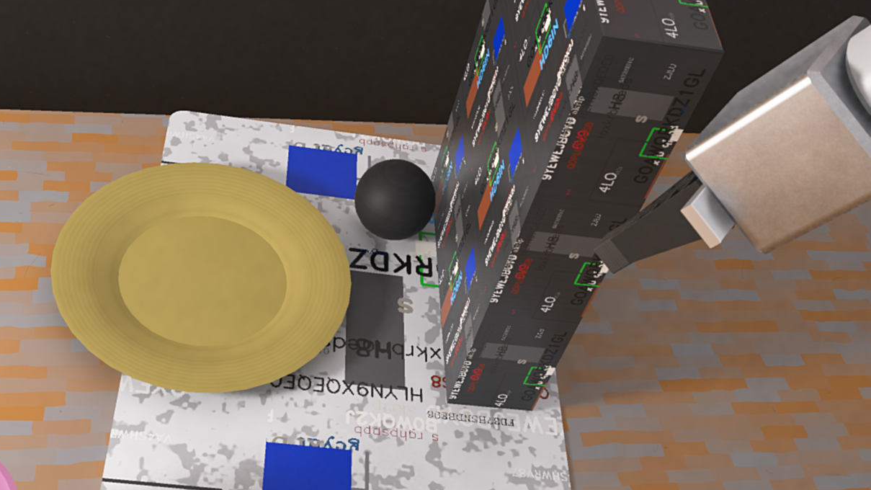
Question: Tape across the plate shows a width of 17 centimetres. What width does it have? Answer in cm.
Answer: 17 centimetres

